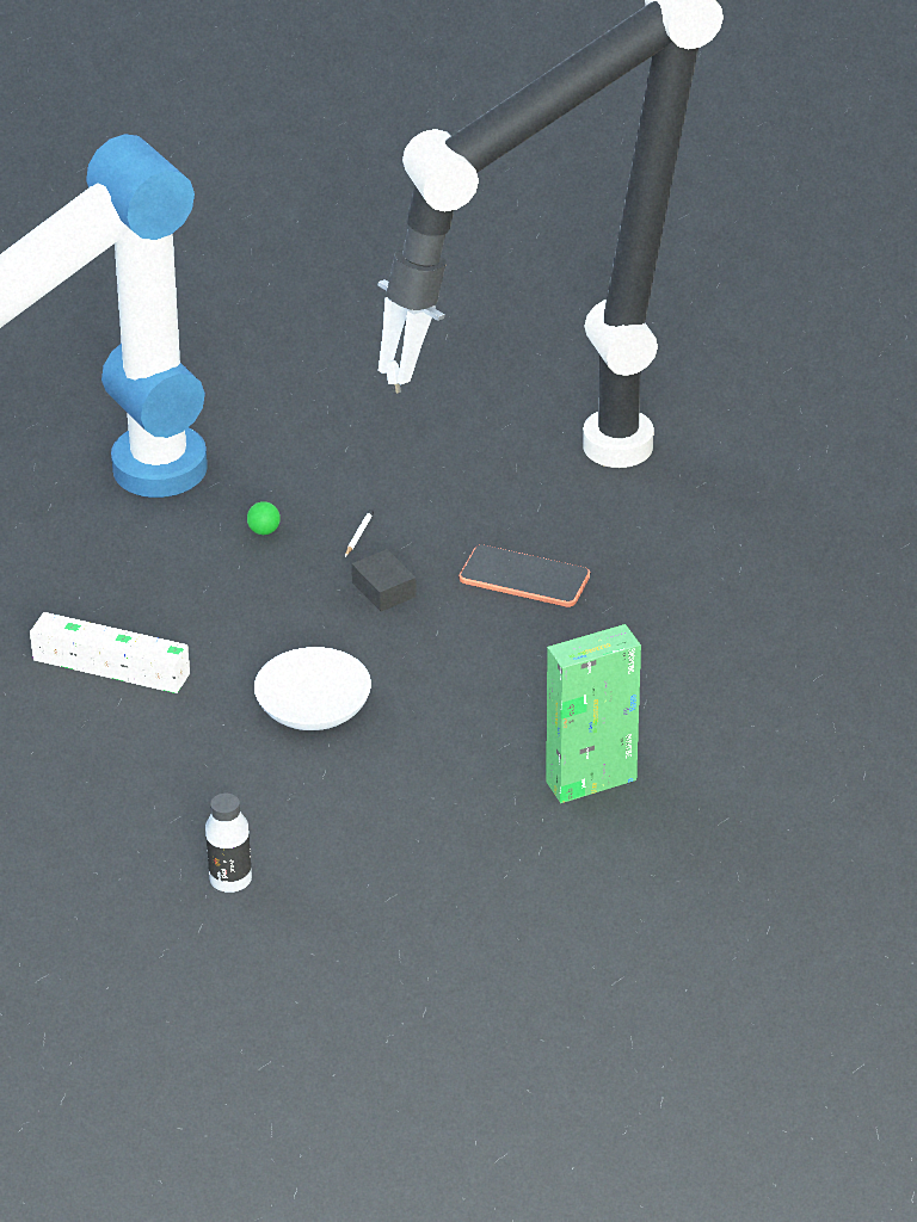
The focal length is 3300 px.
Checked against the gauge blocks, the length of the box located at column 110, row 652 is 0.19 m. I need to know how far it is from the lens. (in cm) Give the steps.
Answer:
True size = 19.0 cm (as stated)
Edge pixels: (29, 634), (189, 670)
Size in the image = √((189 - 29)² + (670 - 634)²) = 164 px
Depth = focal length · true size / size in the image = 3300 · 19.0 / 164 = 382.3 cm
